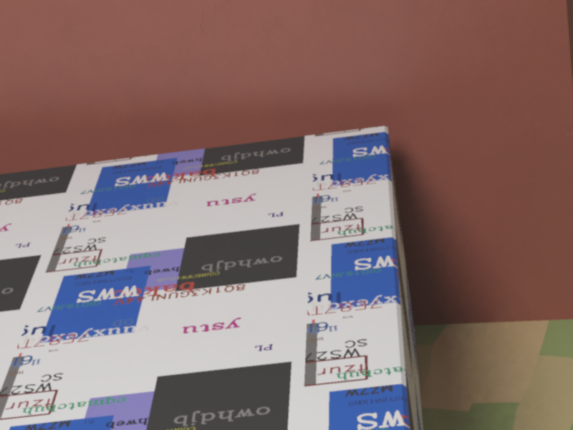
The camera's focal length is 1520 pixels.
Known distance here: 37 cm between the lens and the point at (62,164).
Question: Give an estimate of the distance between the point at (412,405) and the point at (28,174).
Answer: Straight line: 12.2 cm.

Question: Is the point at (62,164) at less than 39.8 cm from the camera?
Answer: Yes.

